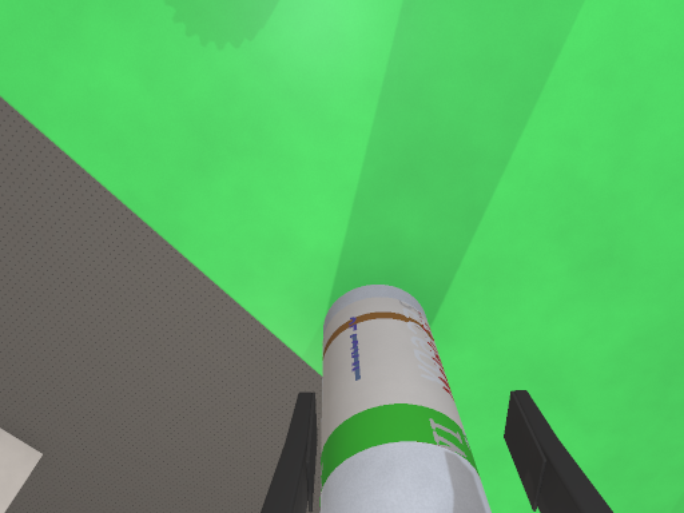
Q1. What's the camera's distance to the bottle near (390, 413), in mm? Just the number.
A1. 196

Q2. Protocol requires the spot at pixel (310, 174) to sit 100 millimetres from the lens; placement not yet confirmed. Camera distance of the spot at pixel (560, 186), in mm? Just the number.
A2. 269

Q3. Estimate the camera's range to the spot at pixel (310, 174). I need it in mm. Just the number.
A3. 262

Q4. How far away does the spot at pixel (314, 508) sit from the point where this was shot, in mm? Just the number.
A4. 1573

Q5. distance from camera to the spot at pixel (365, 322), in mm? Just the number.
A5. 257

